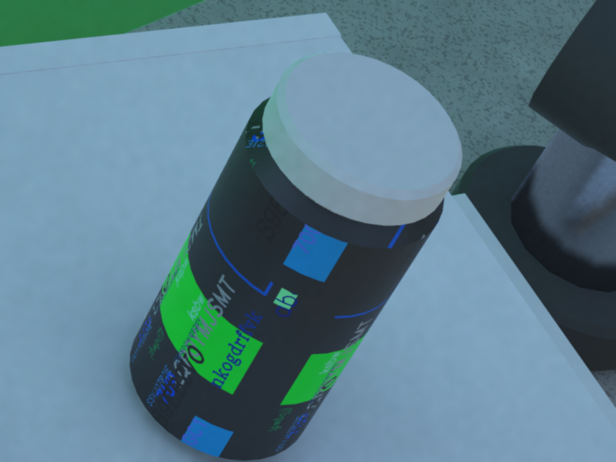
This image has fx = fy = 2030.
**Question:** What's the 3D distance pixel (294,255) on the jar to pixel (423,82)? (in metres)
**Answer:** The distance is about 0.619 m.

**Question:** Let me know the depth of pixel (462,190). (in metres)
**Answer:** Approximately 1.086 m.

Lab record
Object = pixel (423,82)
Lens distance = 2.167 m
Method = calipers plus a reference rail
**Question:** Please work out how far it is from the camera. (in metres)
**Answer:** That's 2.167 m.

